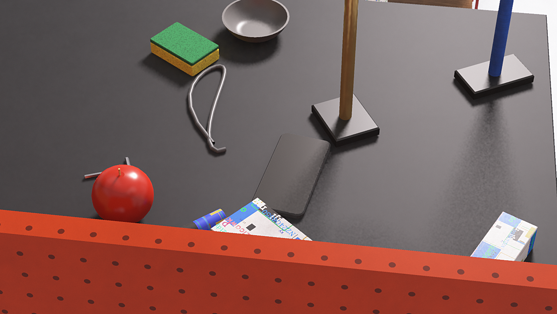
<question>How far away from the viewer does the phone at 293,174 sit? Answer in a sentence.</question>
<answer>The depth is 1.48 meters.</answer>
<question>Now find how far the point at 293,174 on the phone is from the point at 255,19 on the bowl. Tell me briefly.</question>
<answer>0.35 meters or so.</answer>
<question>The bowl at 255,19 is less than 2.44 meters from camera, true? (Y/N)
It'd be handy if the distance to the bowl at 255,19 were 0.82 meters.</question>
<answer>Y</answer>
